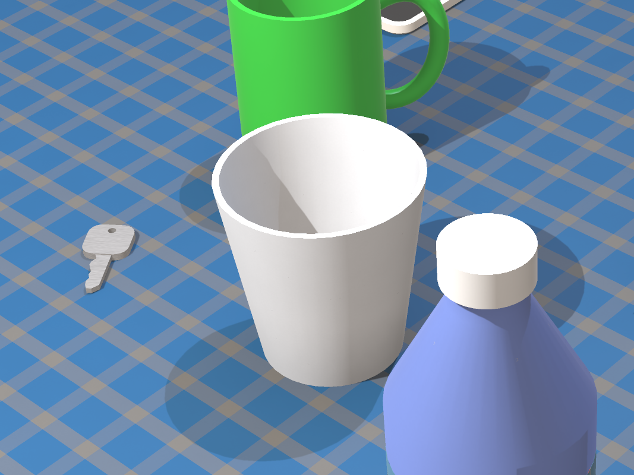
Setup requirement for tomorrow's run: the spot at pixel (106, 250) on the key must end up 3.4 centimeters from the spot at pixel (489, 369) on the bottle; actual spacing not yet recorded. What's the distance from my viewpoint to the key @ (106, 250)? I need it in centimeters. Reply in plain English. Measured from the camera, the key @ (106, 250) is 89.5 centimeters away.
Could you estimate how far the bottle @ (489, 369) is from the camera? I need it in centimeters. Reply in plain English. Along the camera's viewing axis, the bottle @ (489, 369) is 56.3 centimeters out.
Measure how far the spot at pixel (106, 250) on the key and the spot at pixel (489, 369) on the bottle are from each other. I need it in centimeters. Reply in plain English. The distance from the spot at pixel (106, 250) on the key to the spot at pixel (489, 369) on the bottle is 36.7 centimeters.
